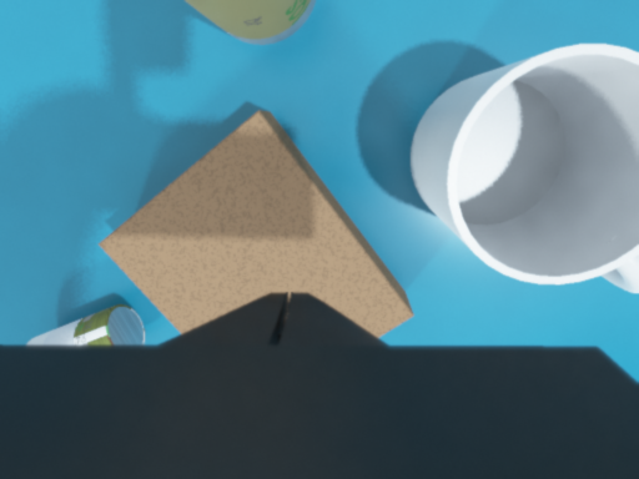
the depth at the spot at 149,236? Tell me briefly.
I'd say 207 millimetres.
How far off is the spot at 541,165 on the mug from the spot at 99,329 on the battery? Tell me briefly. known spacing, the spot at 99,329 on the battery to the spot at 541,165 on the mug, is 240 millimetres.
Using the given value, 240 millimetres.
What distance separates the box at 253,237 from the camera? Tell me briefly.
The camera is 186 millimetres from the box at 253,237.
